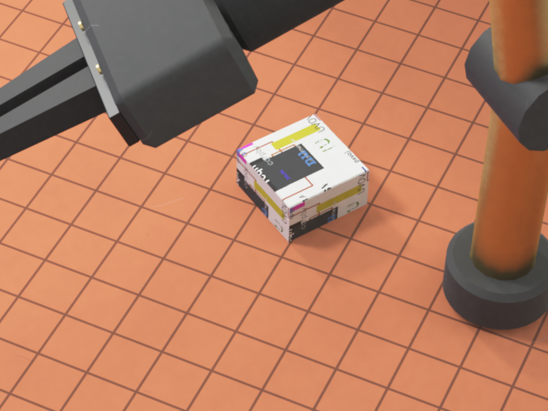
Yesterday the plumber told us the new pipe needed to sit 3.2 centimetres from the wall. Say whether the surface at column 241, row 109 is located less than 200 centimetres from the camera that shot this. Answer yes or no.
Yes
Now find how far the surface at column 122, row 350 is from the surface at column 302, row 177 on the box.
Approx. 17 centimetres
